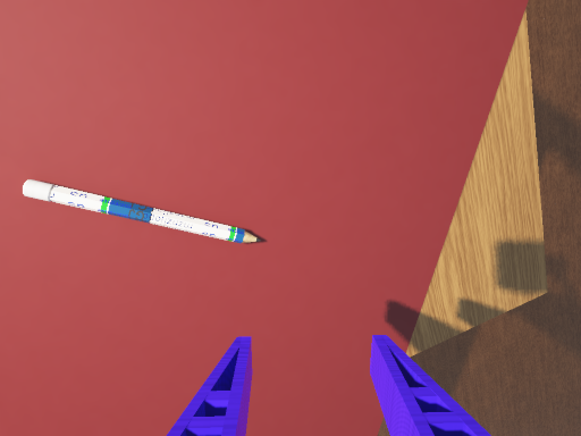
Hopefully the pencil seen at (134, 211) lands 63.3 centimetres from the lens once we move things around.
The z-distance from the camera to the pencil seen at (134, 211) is 19.3 centimetres.
